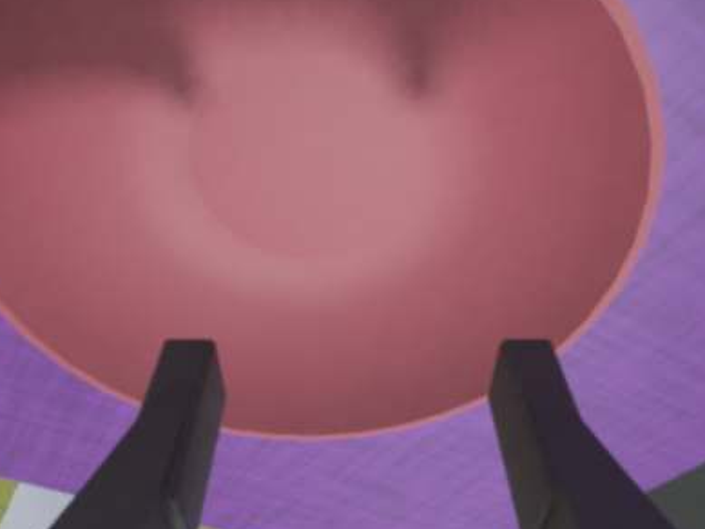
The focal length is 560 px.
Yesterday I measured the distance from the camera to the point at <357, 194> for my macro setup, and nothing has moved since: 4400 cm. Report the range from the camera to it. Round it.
That 4400 cm doesn't fit this picture. I'd estimate 19 cm.

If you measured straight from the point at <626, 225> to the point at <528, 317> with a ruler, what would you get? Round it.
Roughly 5 cm in a straight line.

